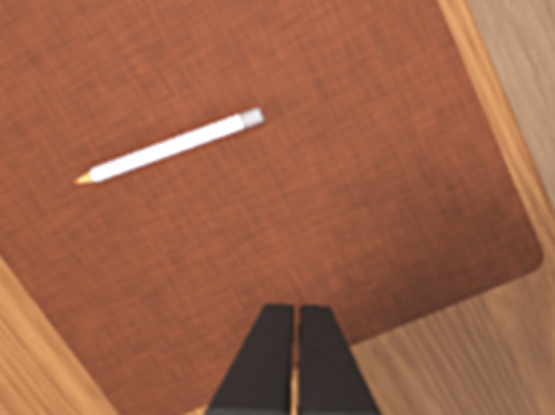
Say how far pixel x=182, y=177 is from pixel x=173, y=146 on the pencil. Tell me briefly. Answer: Close to 2.2 centimetres.
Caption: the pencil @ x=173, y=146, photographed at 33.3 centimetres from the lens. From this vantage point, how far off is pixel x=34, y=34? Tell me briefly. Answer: Depth: 32.1 centimetres.
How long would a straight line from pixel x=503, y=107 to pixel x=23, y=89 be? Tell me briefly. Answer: 25.9 centimetres
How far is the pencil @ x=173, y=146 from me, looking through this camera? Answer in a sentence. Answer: The depth is 33.3 centimetres.
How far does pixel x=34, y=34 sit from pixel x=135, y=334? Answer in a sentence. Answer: I get 18.9 centimetres.
